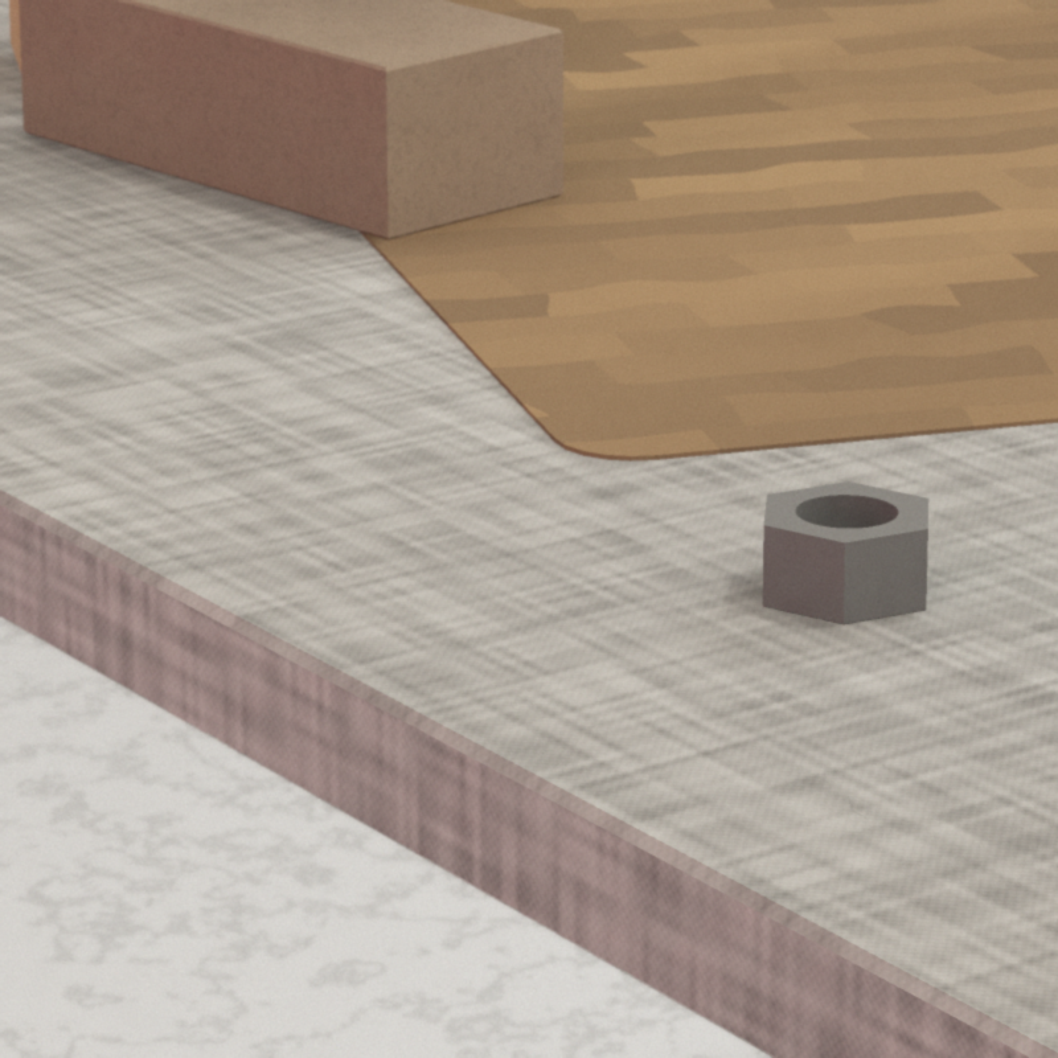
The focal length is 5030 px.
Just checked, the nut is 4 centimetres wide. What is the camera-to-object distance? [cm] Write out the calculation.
True size ≈ 4.0 cm (your figure)
Edge pixels: (763, 552), (927, 552)
Apparent size = 927 − 763 = 164 px
Depth = focal length × true size / apparent size = 5030 × 4.0 / 164 = 122.7 cm
